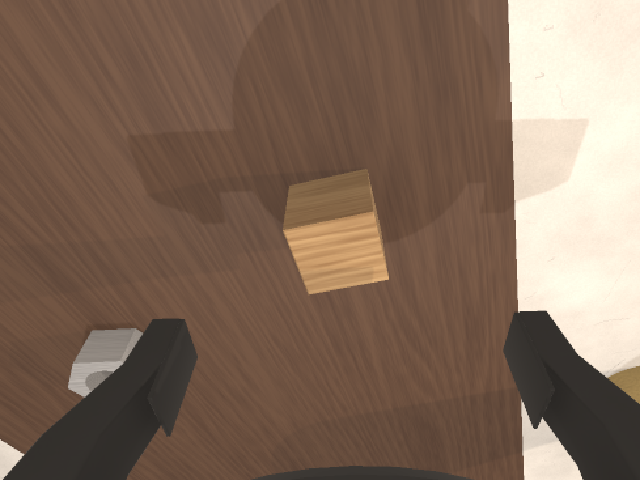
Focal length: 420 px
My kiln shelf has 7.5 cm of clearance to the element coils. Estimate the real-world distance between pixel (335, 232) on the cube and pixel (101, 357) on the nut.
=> 13.9 cm
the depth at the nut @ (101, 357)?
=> 20.6 cm
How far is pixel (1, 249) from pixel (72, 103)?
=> 8.2 cm
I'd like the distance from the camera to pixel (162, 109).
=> 15 cm
